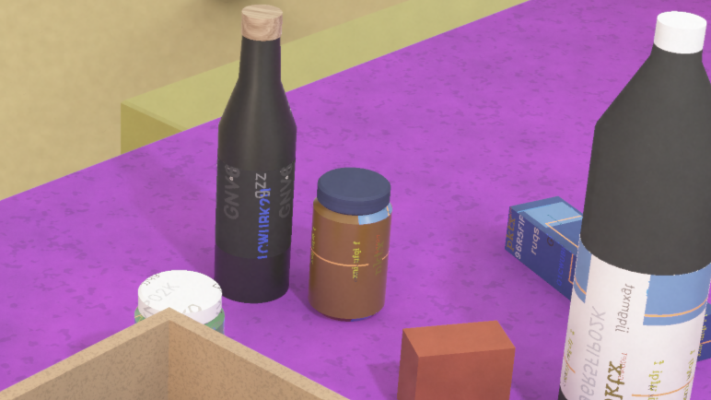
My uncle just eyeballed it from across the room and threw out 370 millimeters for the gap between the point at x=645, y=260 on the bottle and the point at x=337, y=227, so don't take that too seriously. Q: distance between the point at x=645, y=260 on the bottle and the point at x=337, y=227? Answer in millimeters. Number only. 274
